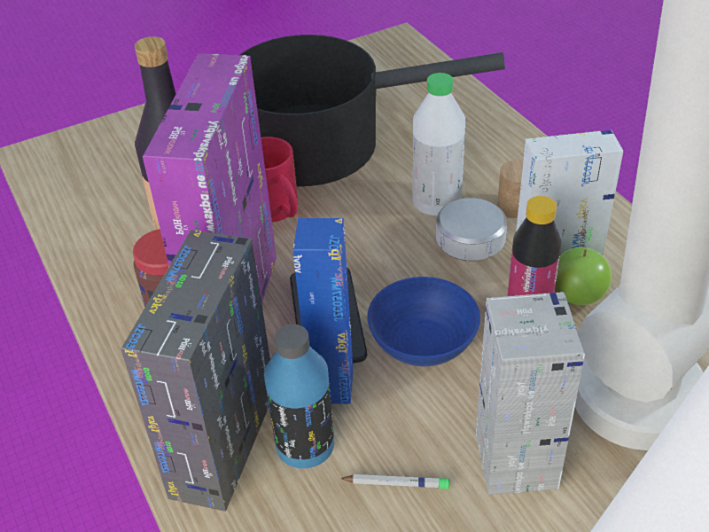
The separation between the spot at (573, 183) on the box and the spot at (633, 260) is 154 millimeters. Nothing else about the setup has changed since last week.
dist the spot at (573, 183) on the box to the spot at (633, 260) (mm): 154
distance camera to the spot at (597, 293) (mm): 743
